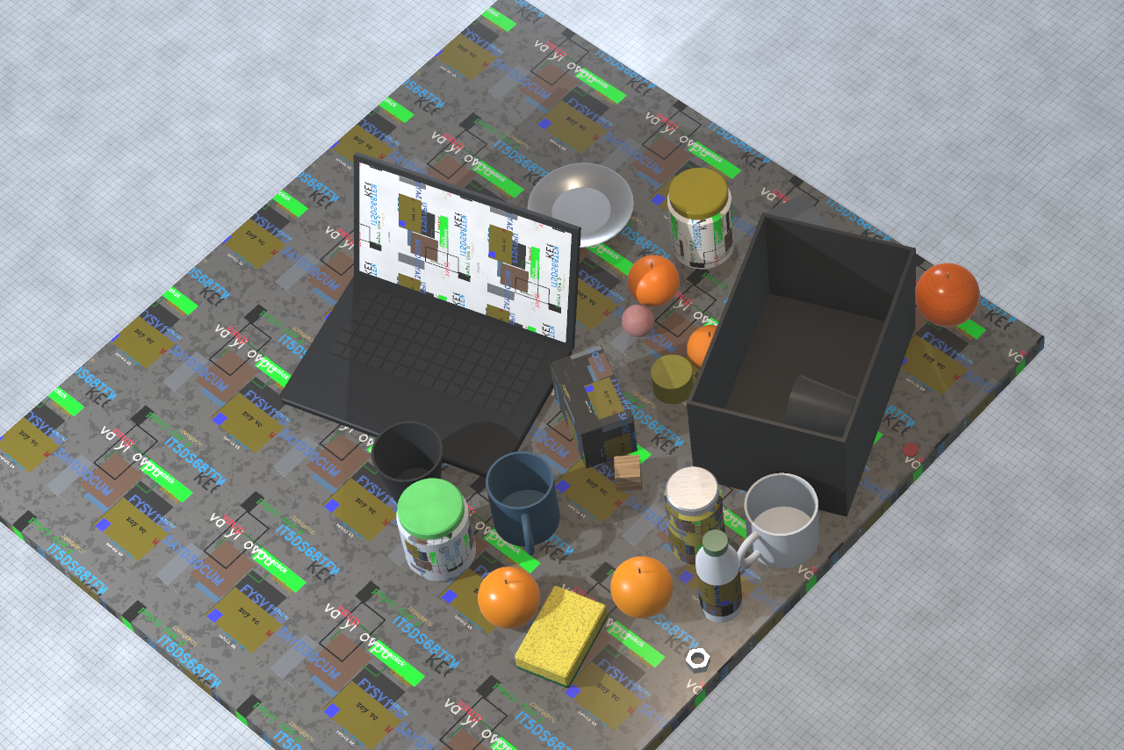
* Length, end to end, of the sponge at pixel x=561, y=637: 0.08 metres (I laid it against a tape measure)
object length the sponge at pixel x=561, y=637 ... 0.08 metres.
